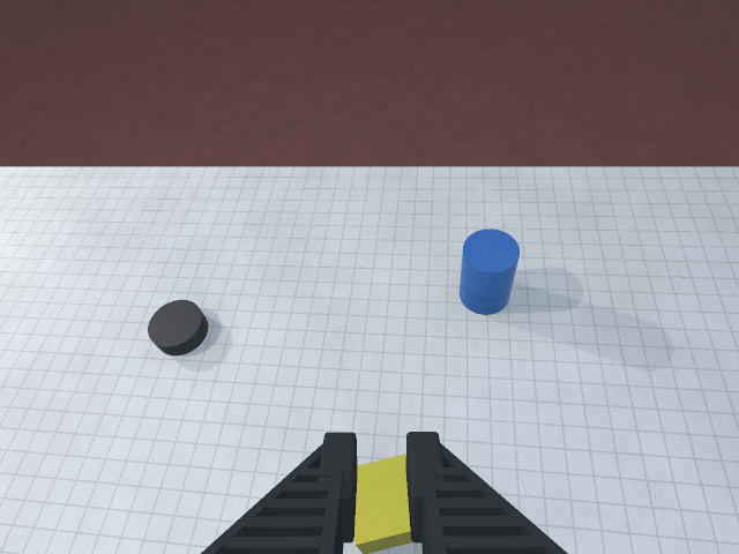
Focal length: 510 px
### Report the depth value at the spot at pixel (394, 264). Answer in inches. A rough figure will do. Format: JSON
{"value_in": 13}

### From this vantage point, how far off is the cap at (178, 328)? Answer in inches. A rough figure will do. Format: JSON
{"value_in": 12}

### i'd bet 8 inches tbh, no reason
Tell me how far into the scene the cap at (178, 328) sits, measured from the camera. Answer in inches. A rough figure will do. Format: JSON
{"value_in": 12}

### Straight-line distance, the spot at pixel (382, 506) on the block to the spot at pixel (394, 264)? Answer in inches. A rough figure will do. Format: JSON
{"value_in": 6}

